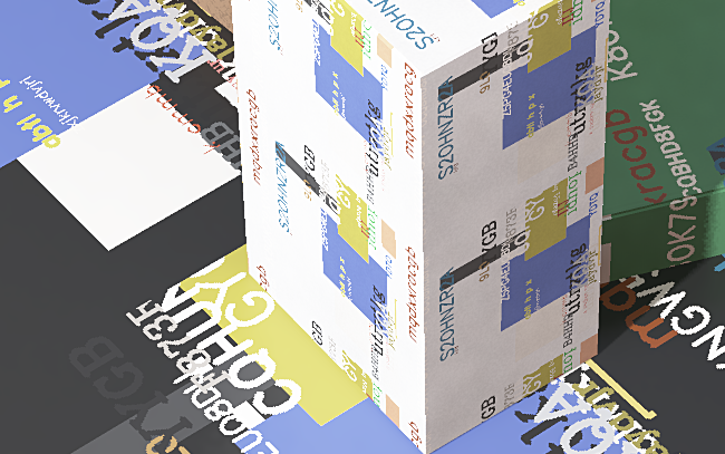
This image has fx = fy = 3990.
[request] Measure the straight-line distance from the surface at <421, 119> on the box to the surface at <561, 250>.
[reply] 0.099 meters
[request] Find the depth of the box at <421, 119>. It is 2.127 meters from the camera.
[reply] 2.127 meters
